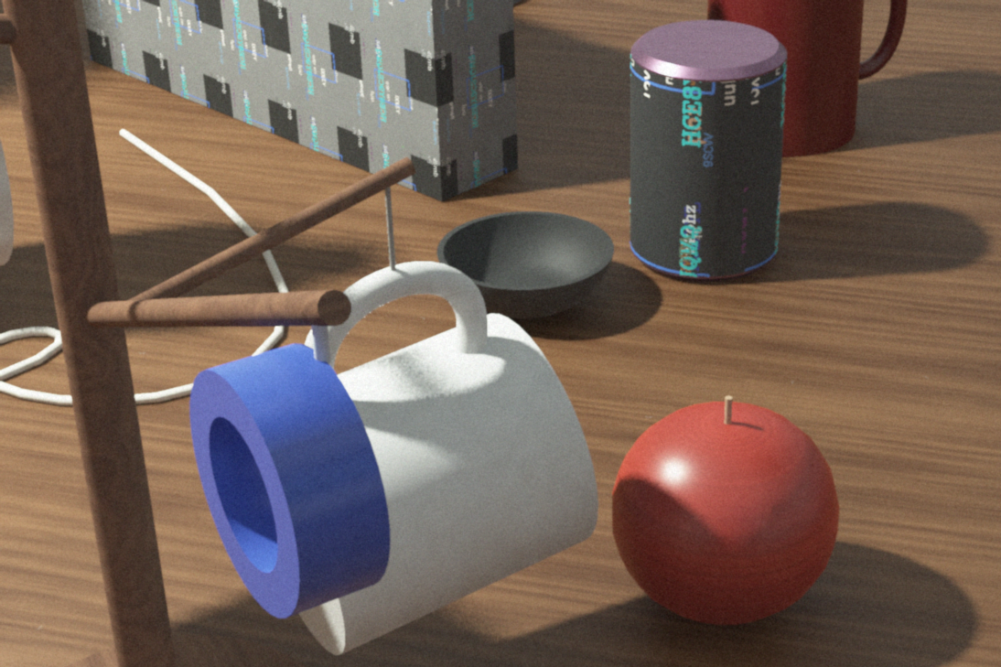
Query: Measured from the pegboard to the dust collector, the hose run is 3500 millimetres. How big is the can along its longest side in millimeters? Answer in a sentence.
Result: The longest visible dimension of the can is 126 millimetres.
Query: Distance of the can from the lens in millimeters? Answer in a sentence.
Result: The can is at a depth of 852 millimetres.
